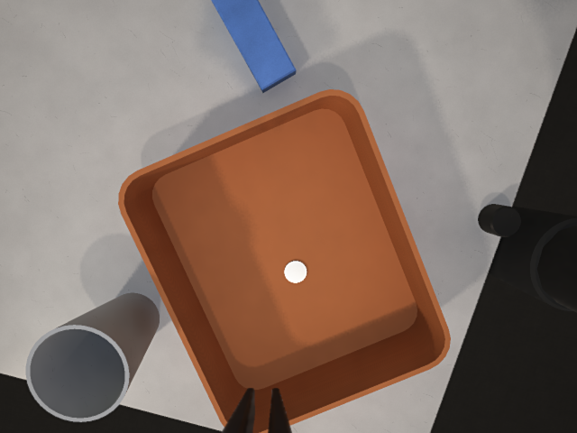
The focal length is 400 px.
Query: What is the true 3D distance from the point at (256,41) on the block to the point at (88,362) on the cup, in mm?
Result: Approx. 311 mm
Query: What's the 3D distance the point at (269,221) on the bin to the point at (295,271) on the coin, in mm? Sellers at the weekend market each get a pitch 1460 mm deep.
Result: Approx. 55 mm
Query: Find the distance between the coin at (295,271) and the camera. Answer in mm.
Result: Approx. 380 mm
